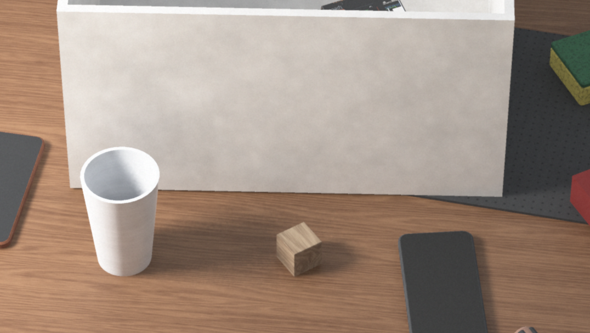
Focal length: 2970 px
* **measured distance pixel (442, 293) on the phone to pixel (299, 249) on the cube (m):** 0.13
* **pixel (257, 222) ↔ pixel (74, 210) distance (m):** 0.17
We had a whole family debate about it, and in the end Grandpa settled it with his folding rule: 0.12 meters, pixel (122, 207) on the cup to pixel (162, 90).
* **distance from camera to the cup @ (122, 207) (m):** 2.52
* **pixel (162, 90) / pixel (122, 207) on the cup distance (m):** 0.12
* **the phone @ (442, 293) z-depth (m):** 2.57
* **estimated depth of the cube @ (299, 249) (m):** 2.57
